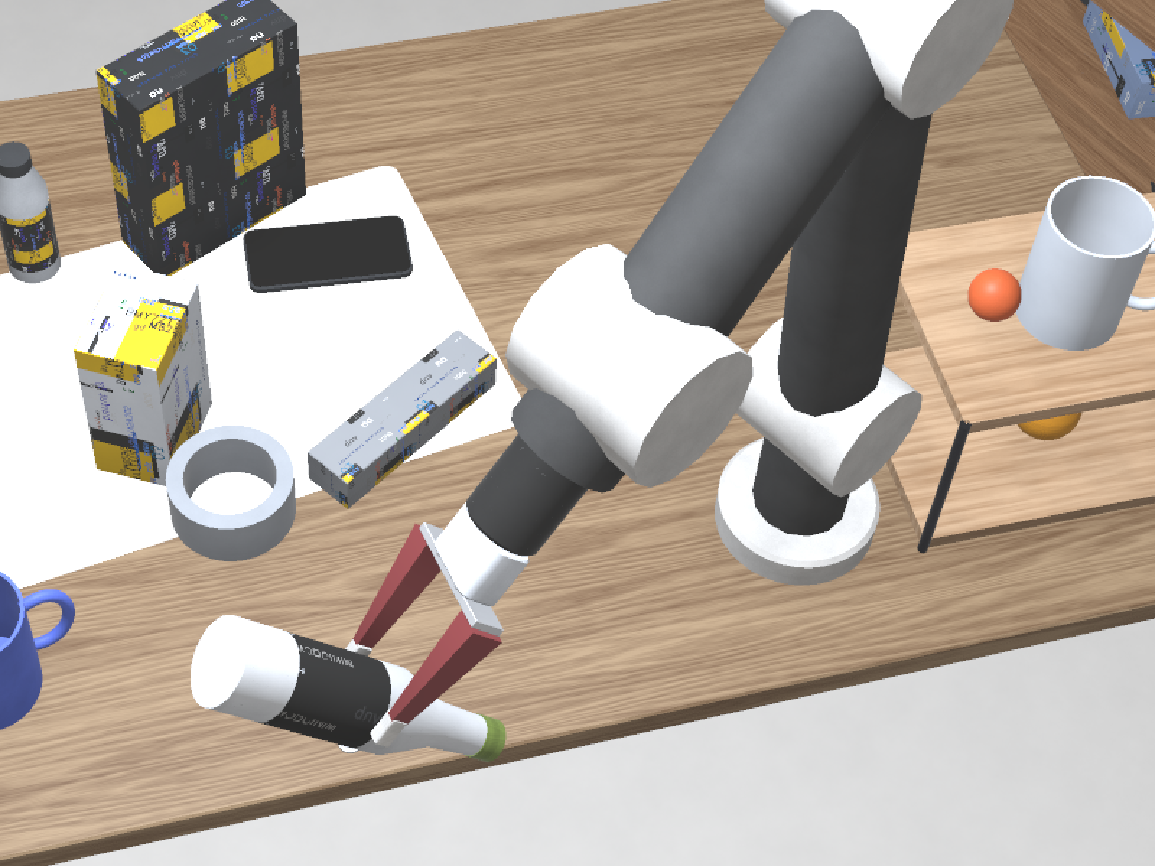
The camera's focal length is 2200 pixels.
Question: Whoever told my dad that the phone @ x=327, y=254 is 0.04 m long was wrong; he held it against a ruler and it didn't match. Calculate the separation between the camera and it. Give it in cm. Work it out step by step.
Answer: Physical size ≈ 14.6 cm
Edge pixels: (246, 262), (407, 245)
Size in the image = √((407 − 246)² + (262 − 245)²) = 162 px
Distance = focal length × physical size / size in the image = 2200 × 14.6 / 162 = 198.3 cm
